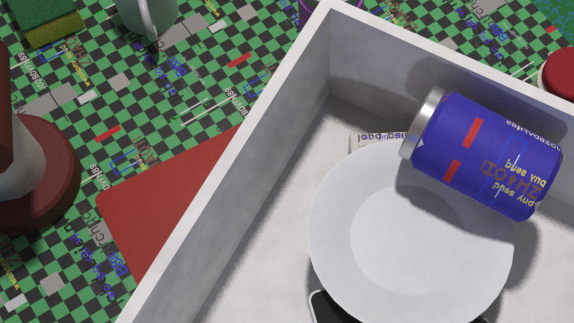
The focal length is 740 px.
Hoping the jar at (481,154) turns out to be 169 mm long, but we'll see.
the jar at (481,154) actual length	142 mm
